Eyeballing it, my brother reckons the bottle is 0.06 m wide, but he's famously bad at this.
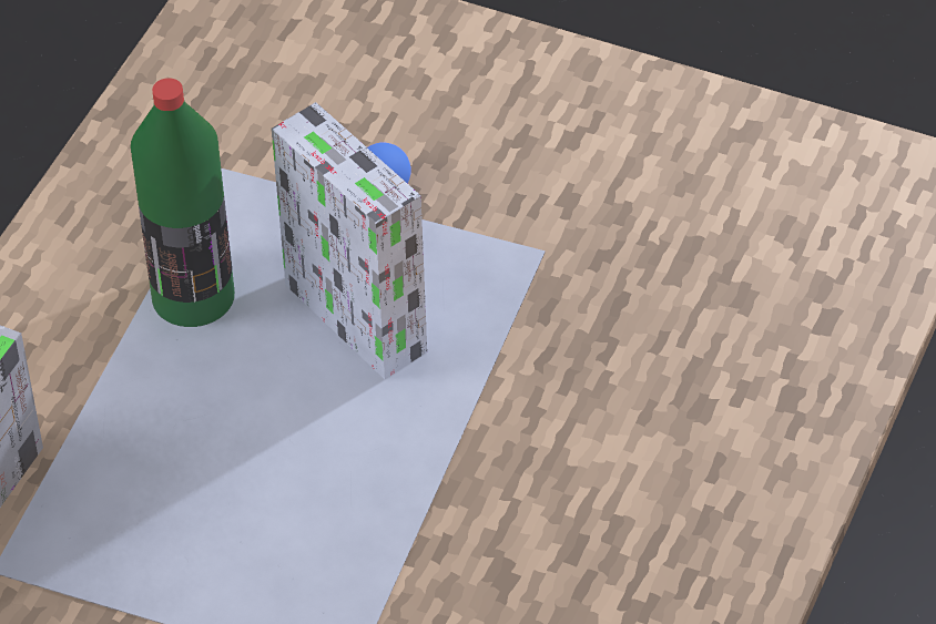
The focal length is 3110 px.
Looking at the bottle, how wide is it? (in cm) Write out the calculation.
Distance ≈ 313.6 cm
Edge pixels: (139, 207), (223, 197)
Size in the image = √((223 − 139)² + (207 − 197)²) = 85 px
Actual size = distance × size in the image ÷ focal length = 313.6 × 85 ÷ 3110 = 8.6 cm
